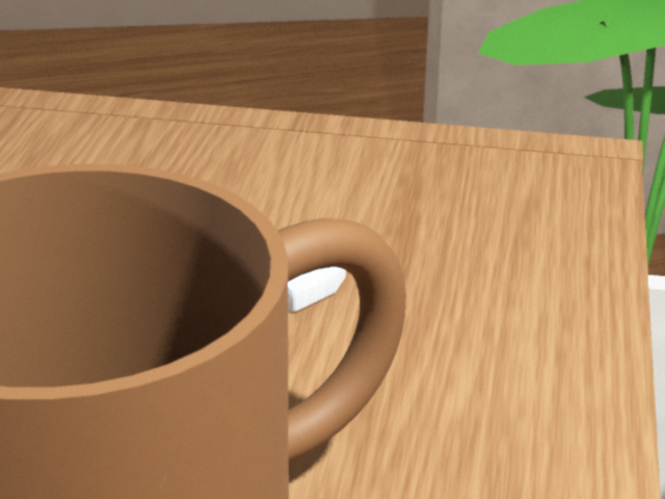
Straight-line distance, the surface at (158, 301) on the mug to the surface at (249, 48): 3237 millimetres.
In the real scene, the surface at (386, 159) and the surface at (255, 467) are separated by 218 millimetres, point to point.
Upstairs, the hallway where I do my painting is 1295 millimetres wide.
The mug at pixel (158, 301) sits 287 millimetres from the camera.
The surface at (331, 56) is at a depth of 3442 millimetres.
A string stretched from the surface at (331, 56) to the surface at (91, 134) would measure 3016 millimetres.
